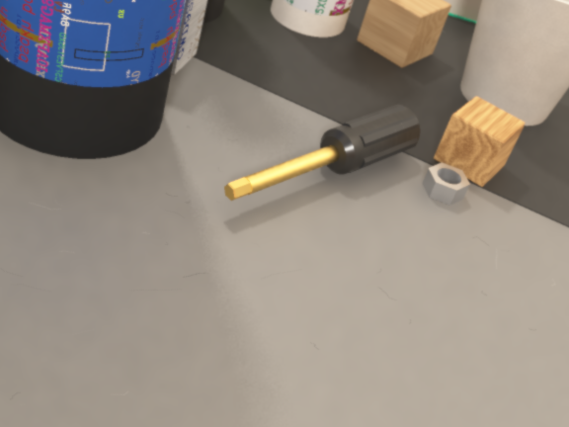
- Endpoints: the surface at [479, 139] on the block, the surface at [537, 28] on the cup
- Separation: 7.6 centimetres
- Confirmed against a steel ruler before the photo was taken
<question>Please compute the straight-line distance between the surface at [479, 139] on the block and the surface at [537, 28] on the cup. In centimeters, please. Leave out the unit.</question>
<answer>7.6</answer>
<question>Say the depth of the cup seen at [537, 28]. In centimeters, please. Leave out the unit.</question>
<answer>48.1</answer>
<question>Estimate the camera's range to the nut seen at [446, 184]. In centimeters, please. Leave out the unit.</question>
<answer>44.6</answer>
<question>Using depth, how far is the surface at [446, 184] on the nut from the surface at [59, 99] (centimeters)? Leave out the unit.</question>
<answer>19.1</answer>
